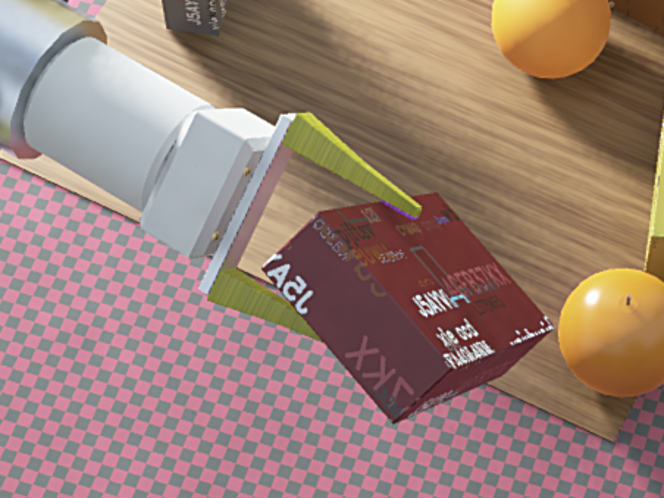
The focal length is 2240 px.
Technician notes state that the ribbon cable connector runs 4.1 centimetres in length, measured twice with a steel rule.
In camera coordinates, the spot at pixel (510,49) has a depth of 147.9 centimetres.
